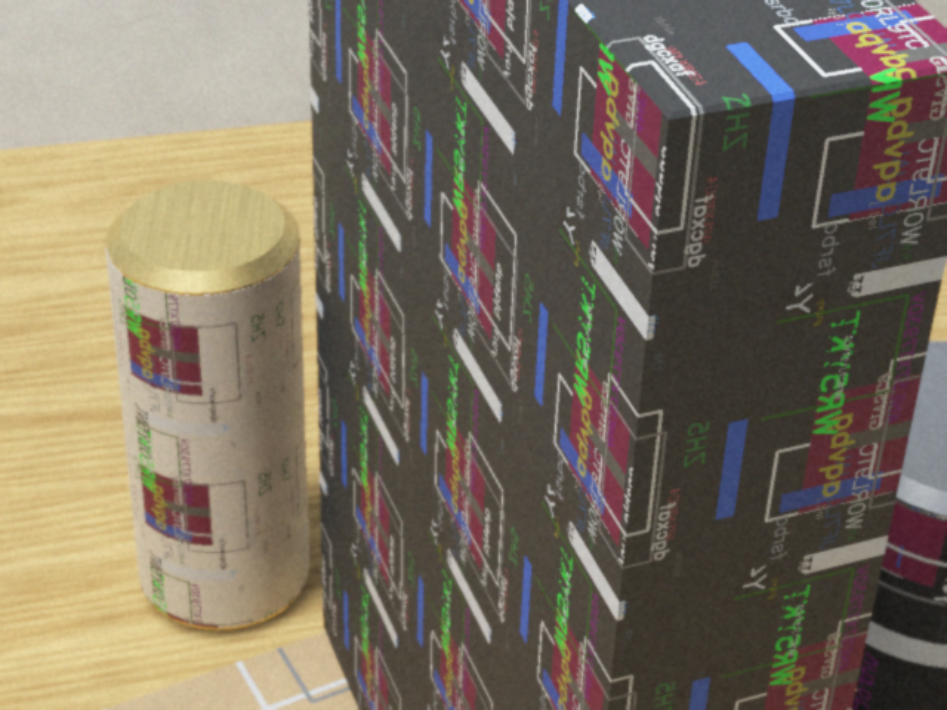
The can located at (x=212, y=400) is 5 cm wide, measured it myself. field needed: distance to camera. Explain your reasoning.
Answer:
Actual size = 5.0 cm (your figure)
Opposite edges: (122, 408), (303, 401)
Size in the image = sqrt((303 - 122)^2 + (408 - 401)^2) = 181 px
Focal length ≈ 2000 px
Depth = focal length * actual size / size in the image = 2000 * 5.0 / 181 = 55.2 cm
